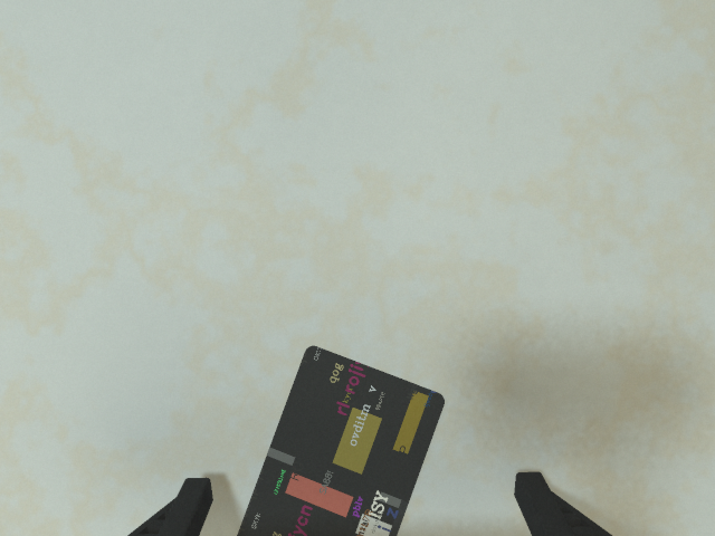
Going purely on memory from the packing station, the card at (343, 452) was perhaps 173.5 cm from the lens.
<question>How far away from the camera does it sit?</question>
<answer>about 16.2 cm</answer>
